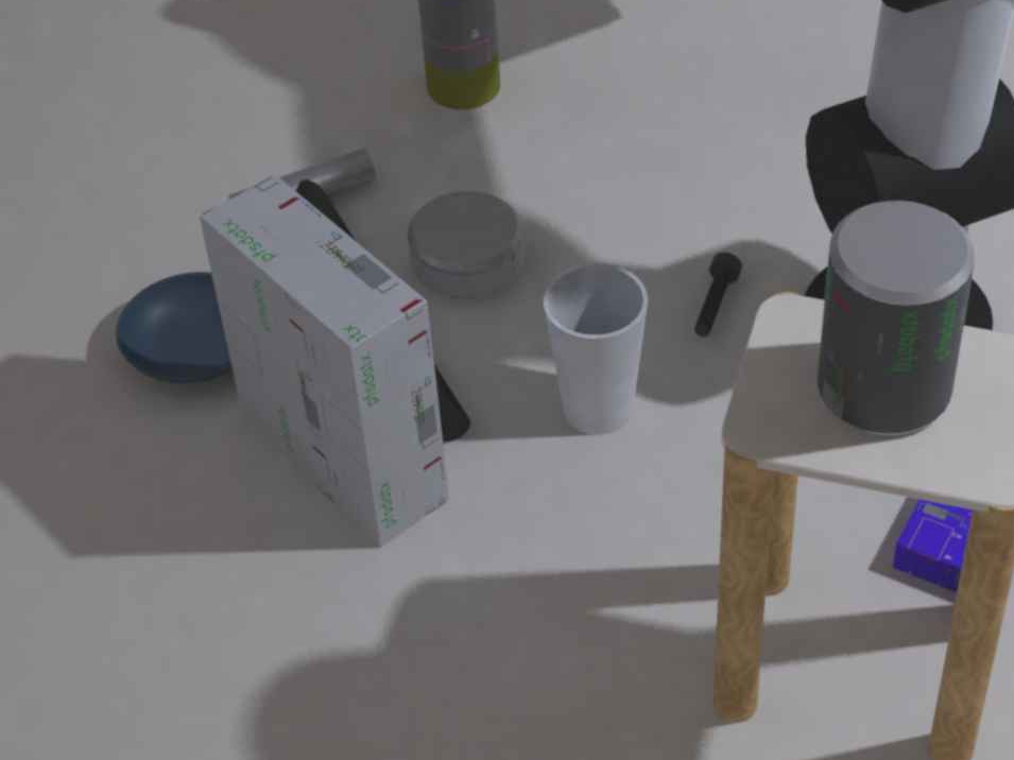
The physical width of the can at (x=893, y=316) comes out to 0.07 m.
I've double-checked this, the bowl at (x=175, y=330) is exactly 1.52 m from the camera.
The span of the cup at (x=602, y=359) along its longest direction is 0.12 m.
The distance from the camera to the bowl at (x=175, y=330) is 1.52 m.
